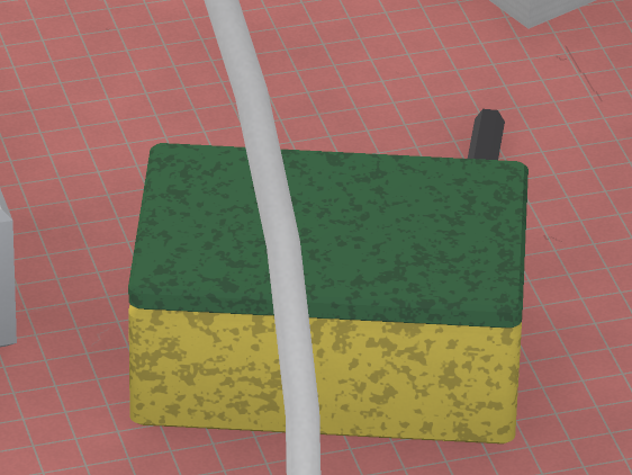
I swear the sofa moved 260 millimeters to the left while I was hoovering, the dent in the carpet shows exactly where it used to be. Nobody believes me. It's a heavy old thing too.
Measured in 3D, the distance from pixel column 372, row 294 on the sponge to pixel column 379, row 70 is 147 millimeters.
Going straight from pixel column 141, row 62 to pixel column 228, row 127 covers 35 millimeters.
